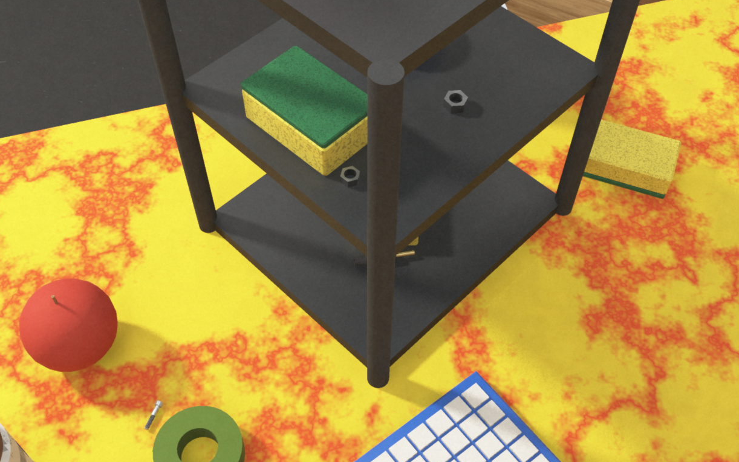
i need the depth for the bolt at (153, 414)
70 centimetres.

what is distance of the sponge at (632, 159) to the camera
82.7 centimetres.

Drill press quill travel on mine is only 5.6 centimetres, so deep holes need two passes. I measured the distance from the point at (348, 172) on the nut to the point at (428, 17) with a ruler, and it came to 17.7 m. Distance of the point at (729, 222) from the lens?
82 centimetres.

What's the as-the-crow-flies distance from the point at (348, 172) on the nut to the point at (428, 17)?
I think there's been a mix-up: it looks like 17.7 centimetres, not 17.7 m.

